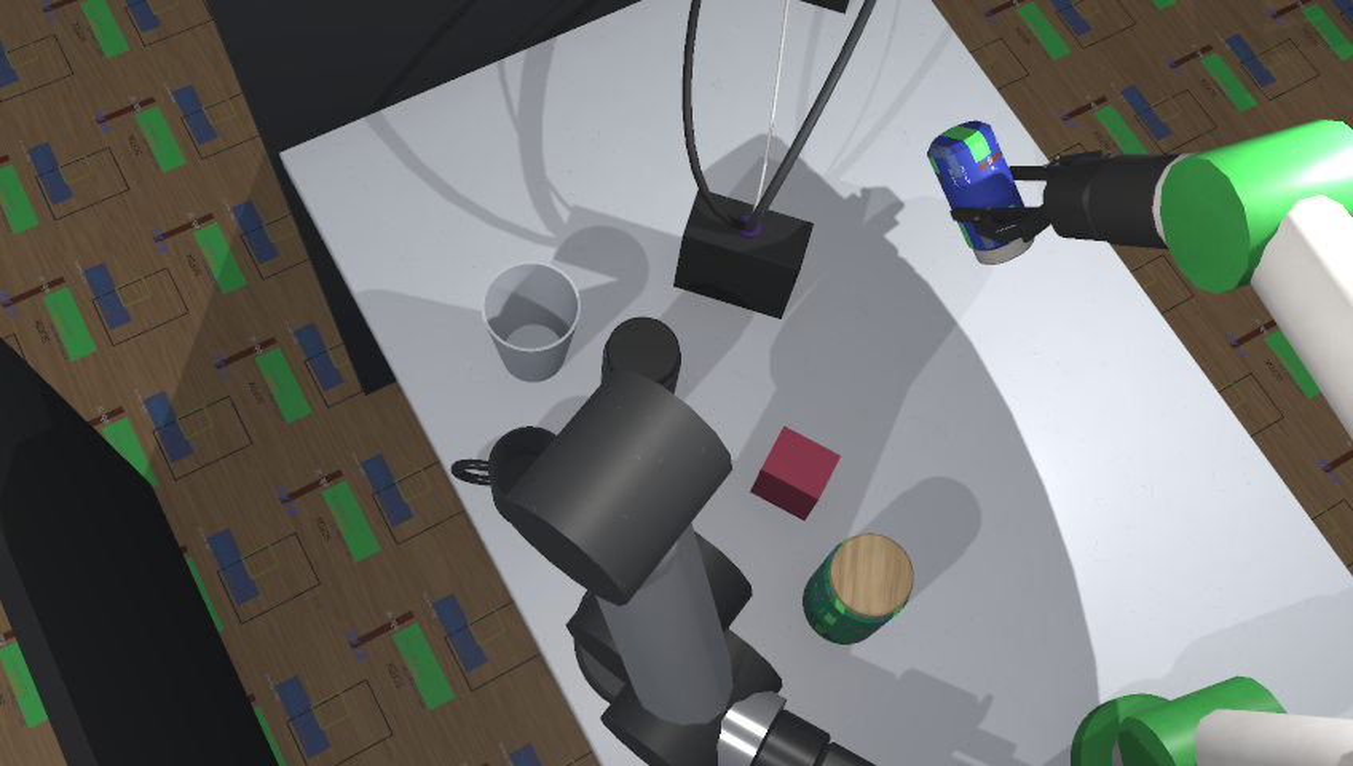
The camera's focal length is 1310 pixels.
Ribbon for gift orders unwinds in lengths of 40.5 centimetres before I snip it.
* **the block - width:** 6 centimetres
